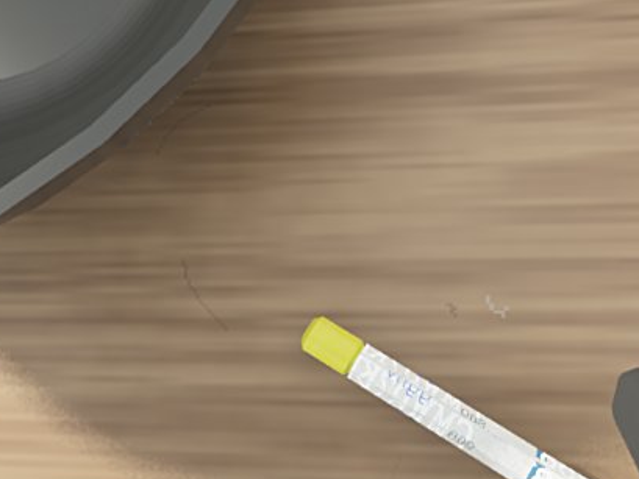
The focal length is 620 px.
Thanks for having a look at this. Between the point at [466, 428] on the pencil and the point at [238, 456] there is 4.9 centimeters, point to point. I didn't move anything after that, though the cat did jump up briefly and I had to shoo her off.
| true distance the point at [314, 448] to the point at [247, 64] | 9 centimeters. |
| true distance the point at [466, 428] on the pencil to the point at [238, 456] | 4.9 centimeters. |
